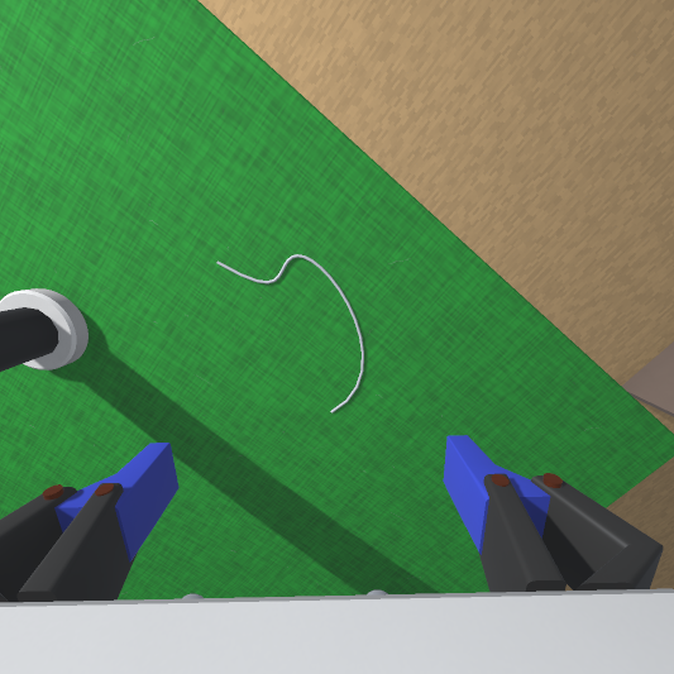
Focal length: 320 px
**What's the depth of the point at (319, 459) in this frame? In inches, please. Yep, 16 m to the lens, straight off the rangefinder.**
I think there's been a mix-up: it looks like 15.6 inches, not 16 m.

